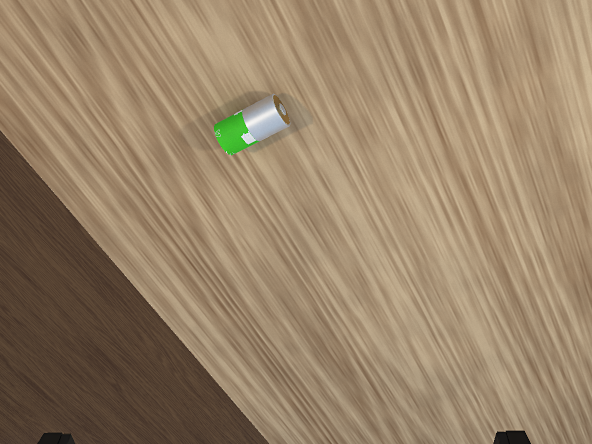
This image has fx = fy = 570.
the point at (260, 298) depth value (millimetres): 531
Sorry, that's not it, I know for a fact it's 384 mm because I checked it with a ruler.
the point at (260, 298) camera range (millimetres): 384
